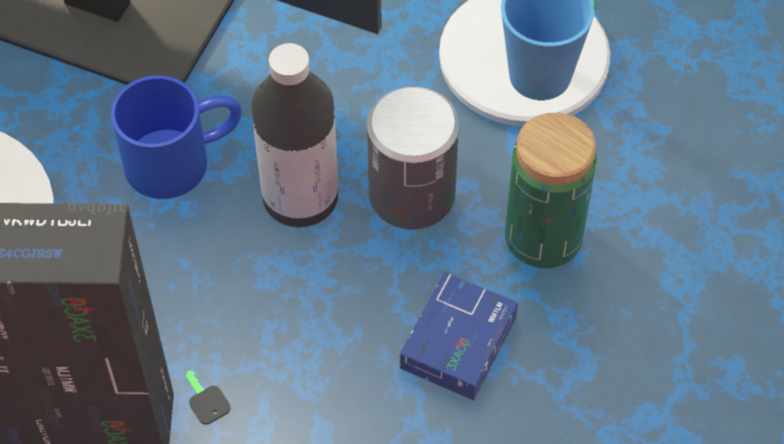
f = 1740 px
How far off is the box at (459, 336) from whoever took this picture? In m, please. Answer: Approximately 1.38 m
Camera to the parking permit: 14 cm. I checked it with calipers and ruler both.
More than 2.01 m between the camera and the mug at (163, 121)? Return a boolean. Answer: False
